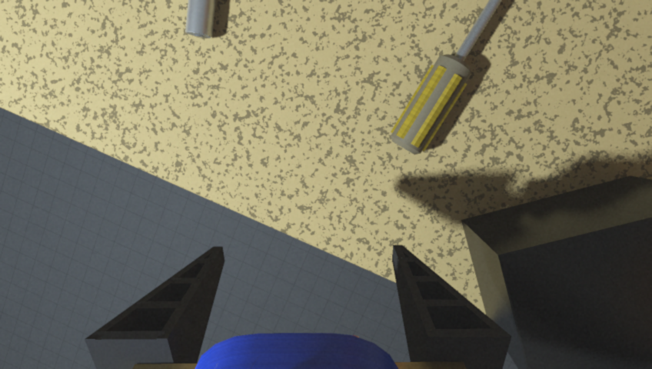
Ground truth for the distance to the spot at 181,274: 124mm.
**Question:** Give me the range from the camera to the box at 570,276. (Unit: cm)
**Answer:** 15.8

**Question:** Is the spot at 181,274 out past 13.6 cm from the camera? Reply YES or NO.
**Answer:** NO

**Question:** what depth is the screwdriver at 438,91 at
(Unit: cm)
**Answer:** 19.4

